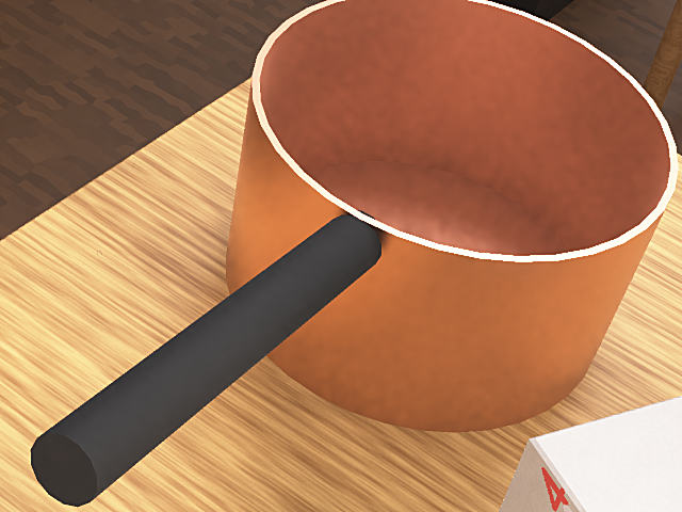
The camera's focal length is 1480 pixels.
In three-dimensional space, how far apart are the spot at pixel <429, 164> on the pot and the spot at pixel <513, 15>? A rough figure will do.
4 inches
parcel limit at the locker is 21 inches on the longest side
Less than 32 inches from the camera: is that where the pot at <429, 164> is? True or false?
true
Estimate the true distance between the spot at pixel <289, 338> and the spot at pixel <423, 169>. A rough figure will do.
6 inches
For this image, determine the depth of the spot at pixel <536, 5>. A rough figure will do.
80 inches
